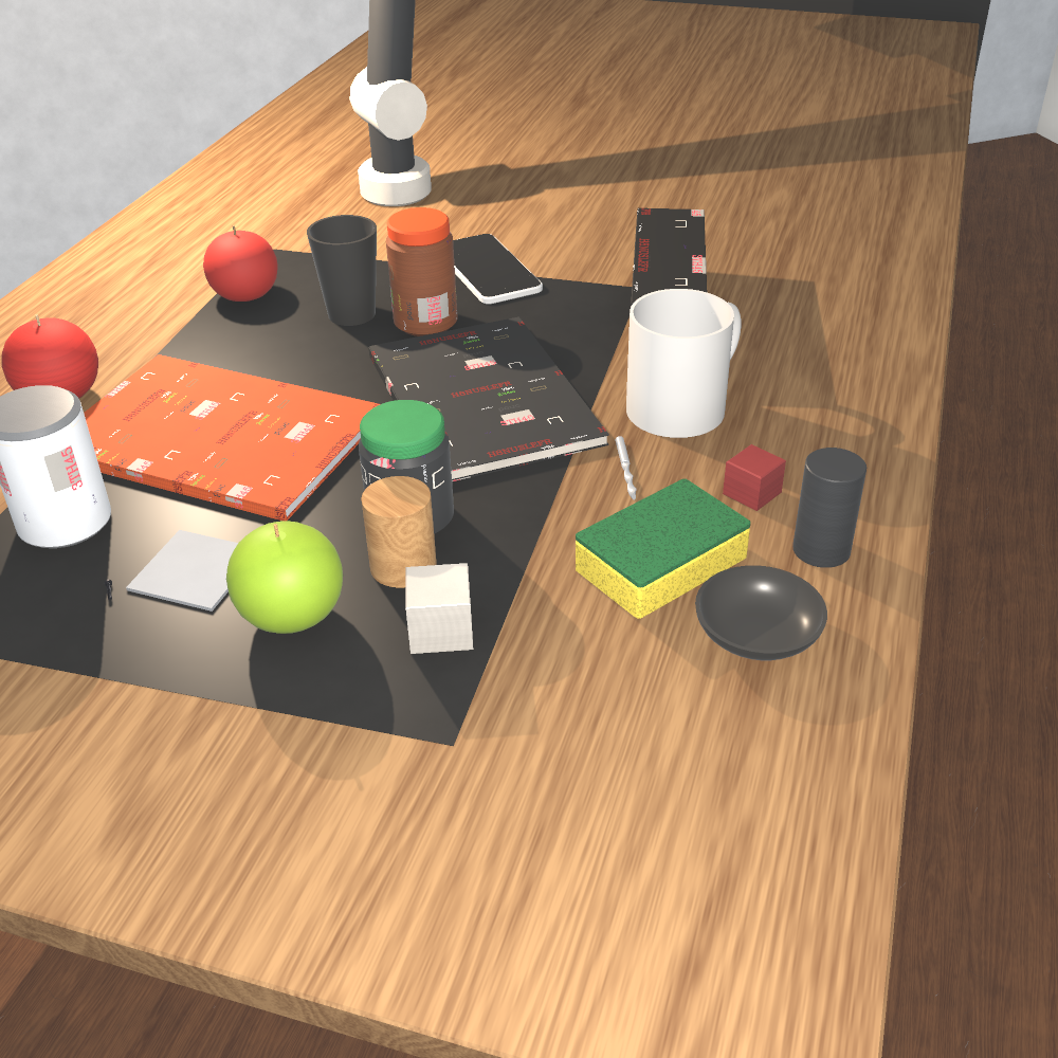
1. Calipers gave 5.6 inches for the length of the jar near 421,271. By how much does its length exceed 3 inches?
2.6 inches.
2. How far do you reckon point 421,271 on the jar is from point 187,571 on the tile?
18.4 inches.
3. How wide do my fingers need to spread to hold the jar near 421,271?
2.9 inches.
